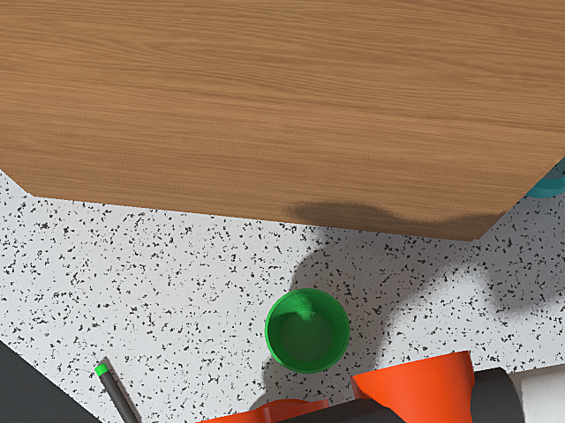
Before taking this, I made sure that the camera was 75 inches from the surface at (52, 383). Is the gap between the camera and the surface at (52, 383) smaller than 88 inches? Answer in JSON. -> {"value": true}
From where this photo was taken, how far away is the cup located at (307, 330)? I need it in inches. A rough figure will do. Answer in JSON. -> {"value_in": 49}
